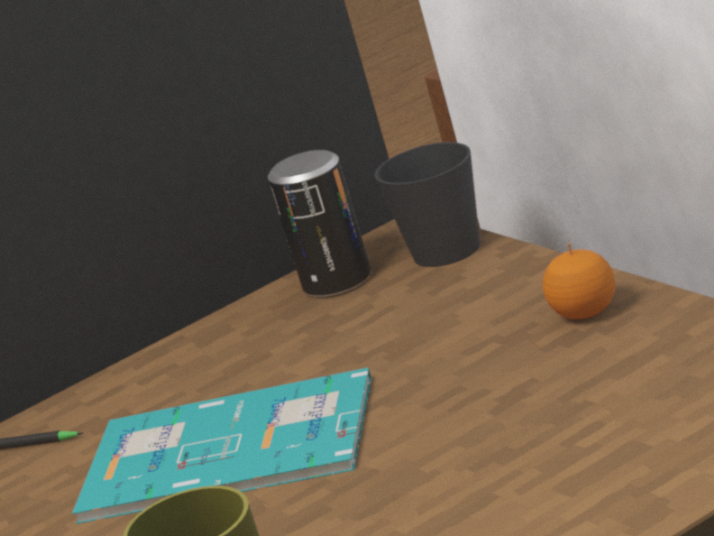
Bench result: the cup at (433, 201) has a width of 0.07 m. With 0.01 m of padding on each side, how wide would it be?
0.09 m.
